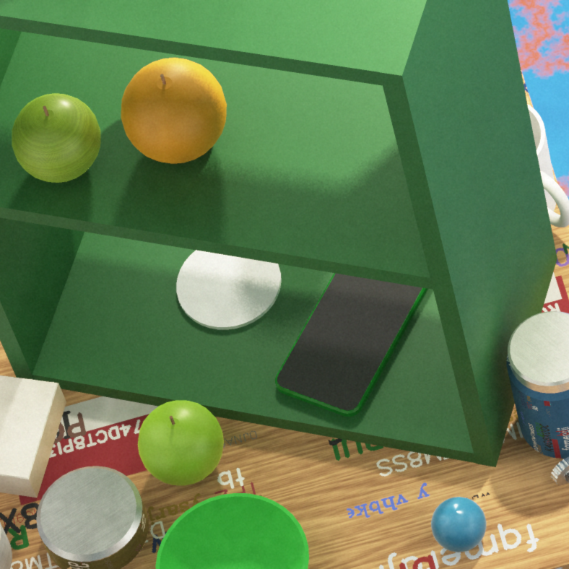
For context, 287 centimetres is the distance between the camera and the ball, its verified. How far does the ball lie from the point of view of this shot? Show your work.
Depth ≈ 287.0 cm, as given
Answer: 287.0 cm
